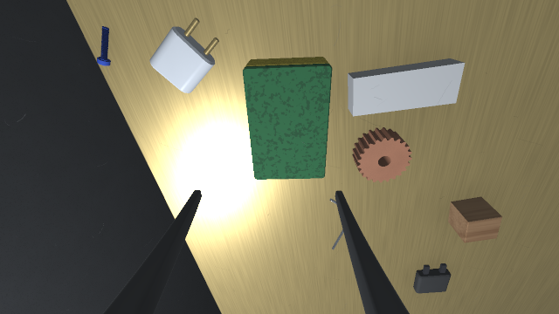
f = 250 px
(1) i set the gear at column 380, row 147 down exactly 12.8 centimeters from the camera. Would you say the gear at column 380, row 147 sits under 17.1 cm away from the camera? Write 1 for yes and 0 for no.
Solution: 1
